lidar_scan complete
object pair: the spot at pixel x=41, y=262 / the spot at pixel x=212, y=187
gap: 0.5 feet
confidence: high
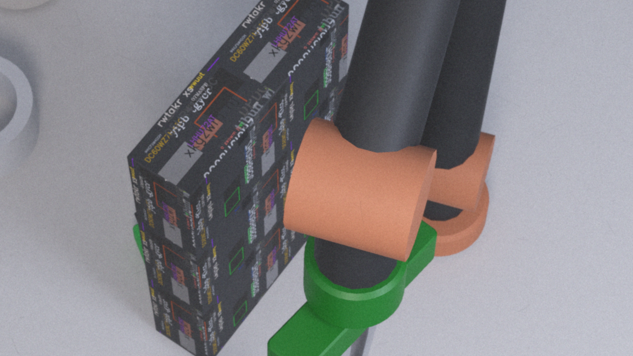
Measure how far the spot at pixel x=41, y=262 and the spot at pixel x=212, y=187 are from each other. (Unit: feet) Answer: 0.5 feet
